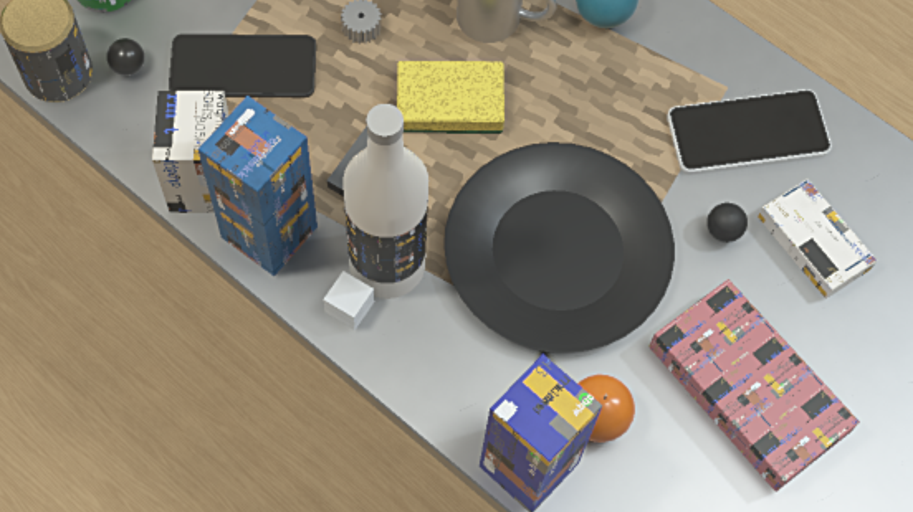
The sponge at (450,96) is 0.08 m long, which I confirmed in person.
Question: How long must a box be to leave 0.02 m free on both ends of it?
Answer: 0.12 m.

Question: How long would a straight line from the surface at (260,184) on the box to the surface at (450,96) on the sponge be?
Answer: Around 0.22 m.

